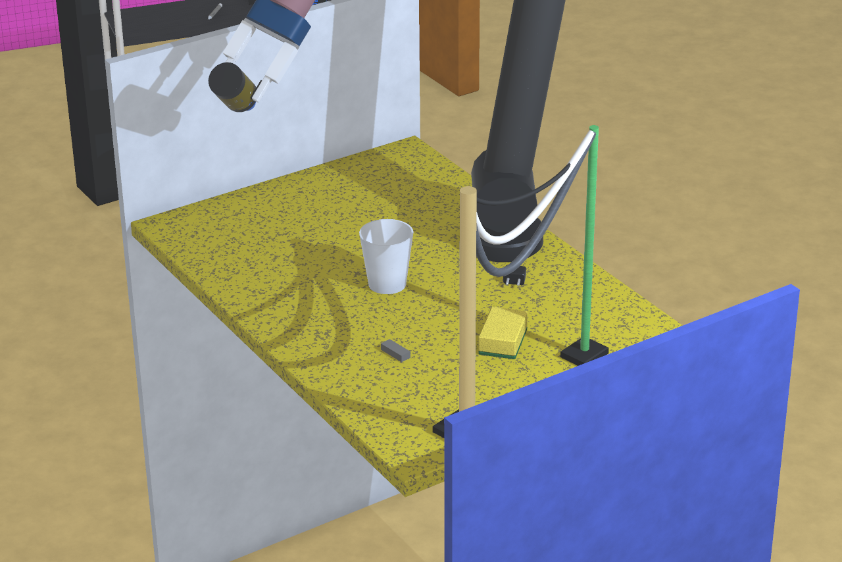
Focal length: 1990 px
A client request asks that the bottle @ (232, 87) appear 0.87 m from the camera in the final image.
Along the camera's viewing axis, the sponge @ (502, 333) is 3.2 m out.
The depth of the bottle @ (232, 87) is 3.28 m.
